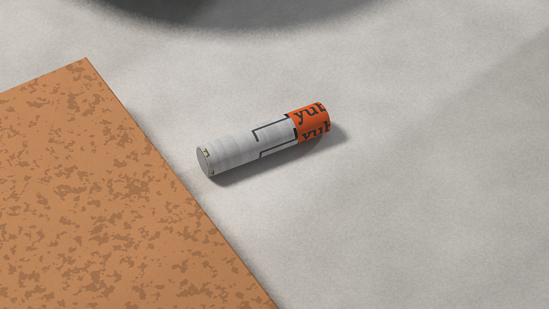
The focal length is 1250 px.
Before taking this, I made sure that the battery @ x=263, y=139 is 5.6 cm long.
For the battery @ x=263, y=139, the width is 1.3 cm.
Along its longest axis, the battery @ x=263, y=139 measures 5.6 cm.
